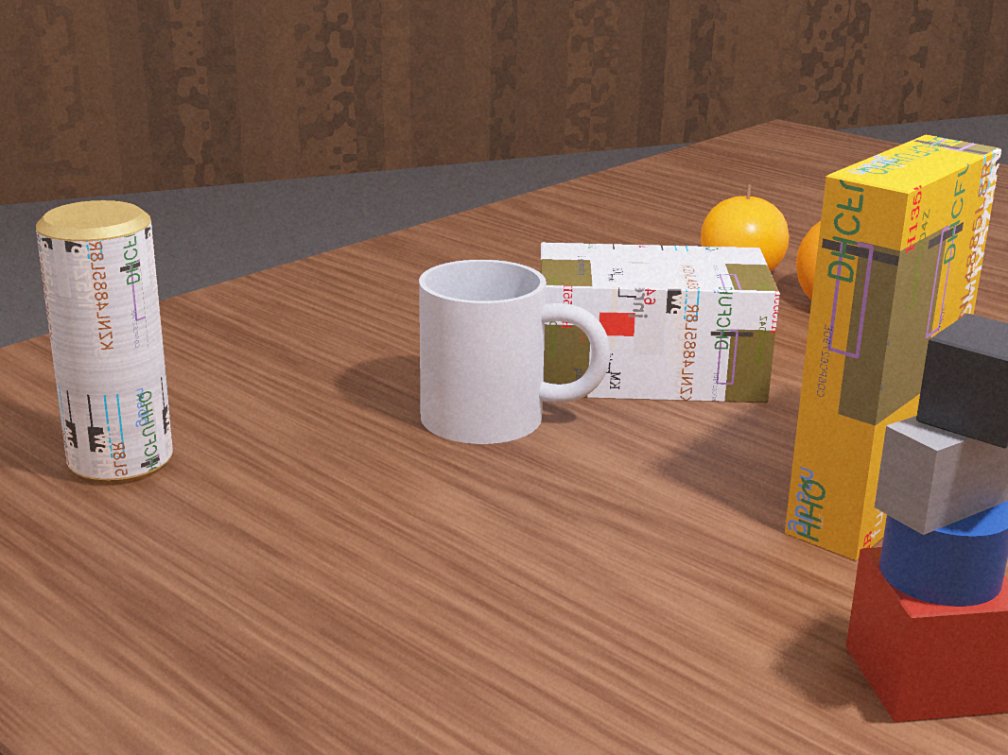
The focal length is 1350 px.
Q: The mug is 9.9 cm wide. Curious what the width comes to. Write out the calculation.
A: Physical size = 9.9 cm (your figure)
No estimate is needed, so the answer is 9.9 cm.
